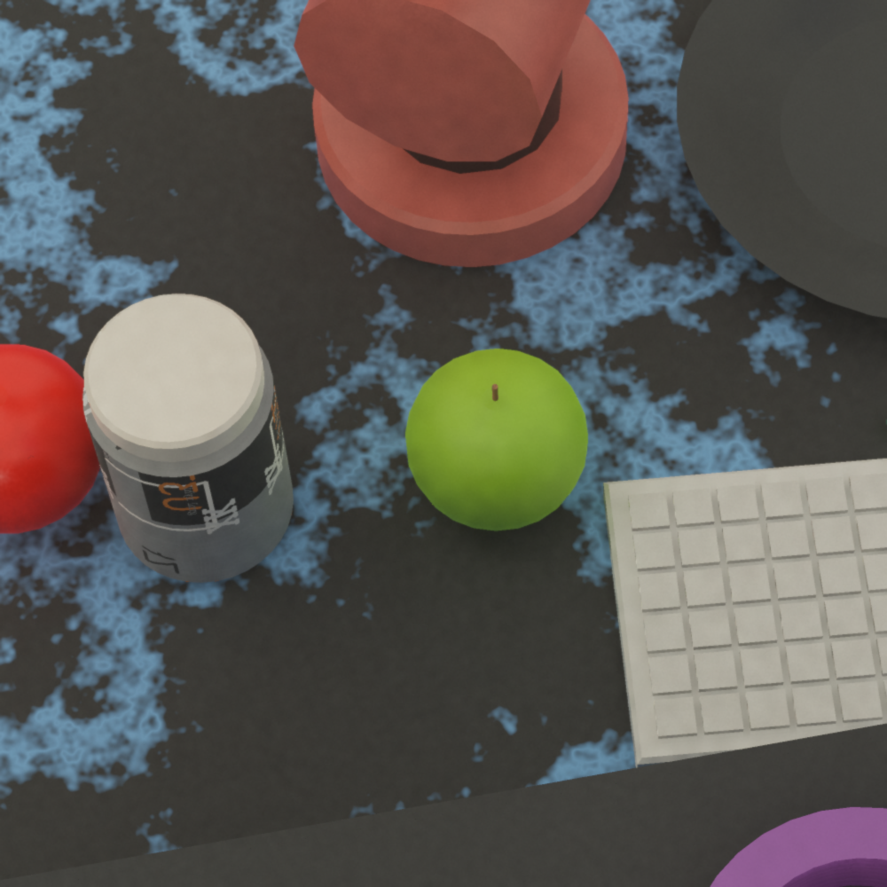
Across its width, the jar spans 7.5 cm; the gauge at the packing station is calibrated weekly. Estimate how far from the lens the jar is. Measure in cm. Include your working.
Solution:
Actual span: about 7.5 cm (given)
Endpoints: (99, 462), (279, 414)
Span in the image = sqrt((279 - 99)^2 + (462 - 414)^2) = 186 px
Focal length: about 2730 px
Depth = focal length * actual span / span in the image = 2730 * 7.5 / 186 = 110.1 cm
